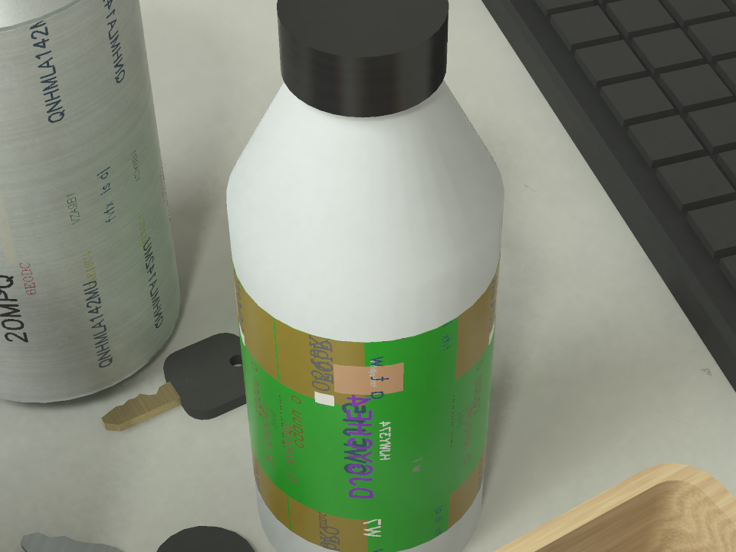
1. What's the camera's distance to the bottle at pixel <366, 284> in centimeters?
around 27.5 cm
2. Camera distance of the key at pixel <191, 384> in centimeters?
around 38.6 cm
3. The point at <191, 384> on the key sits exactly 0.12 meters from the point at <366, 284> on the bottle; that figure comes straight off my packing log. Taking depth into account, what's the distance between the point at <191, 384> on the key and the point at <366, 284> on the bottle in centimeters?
12 cm
